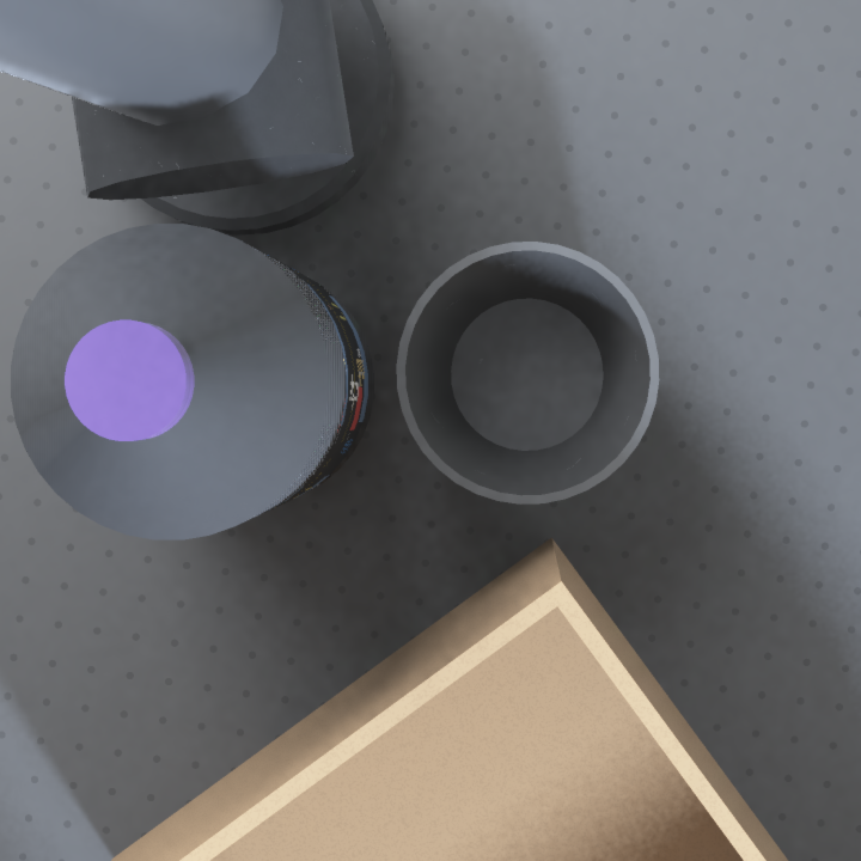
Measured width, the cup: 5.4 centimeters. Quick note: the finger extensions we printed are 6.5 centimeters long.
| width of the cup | 5.4 centimeters. |
